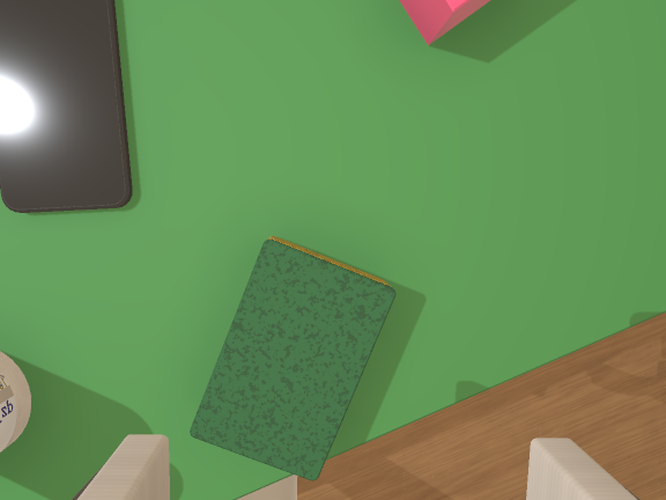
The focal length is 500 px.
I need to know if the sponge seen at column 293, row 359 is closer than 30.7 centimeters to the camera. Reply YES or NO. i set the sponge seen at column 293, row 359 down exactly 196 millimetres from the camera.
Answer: YES.
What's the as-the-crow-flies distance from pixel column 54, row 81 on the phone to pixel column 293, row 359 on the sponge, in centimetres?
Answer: It comes to 14.9 centimeters.
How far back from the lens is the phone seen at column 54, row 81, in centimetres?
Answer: 20.2 centimeters.
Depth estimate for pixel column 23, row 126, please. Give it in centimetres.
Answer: 20.3 centimeters.
